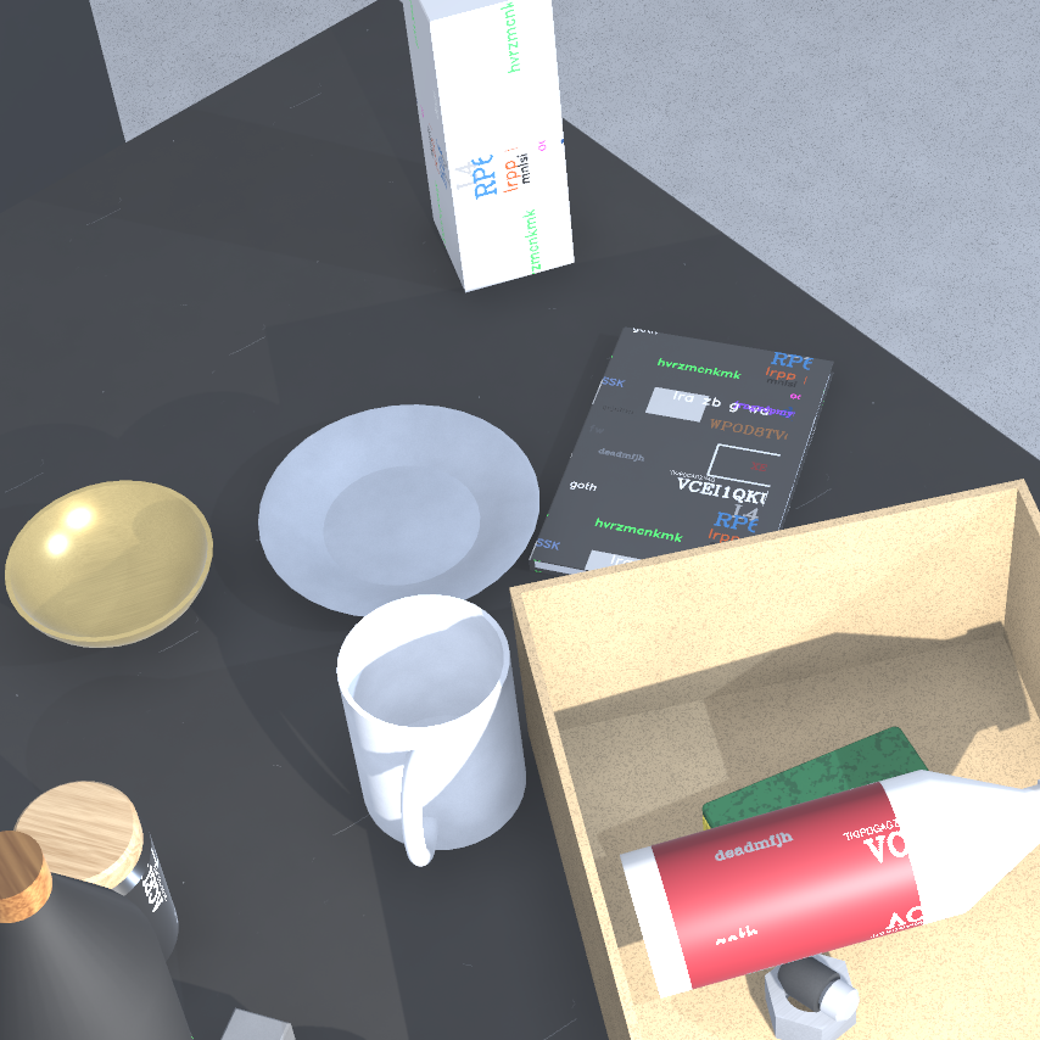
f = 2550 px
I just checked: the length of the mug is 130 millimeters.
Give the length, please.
130 millimeters
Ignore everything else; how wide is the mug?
83 millimeters
